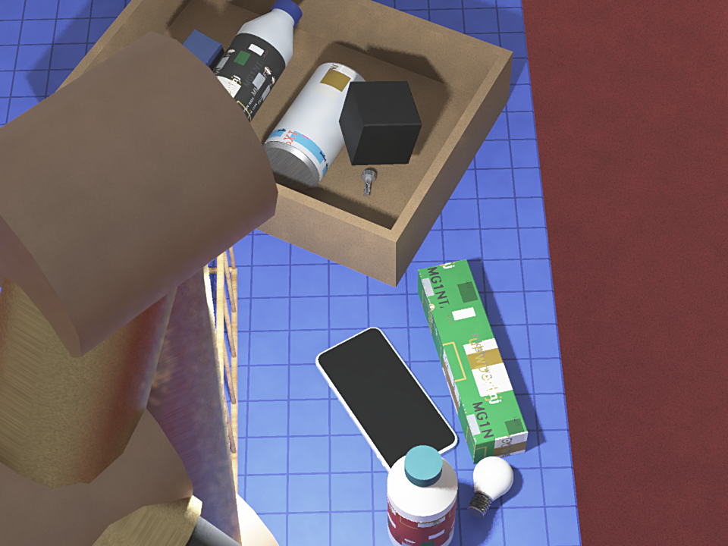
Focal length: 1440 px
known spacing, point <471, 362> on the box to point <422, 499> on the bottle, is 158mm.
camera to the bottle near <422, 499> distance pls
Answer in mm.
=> 1015mm
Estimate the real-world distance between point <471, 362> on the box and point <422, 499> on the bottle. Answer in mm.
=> 158mm
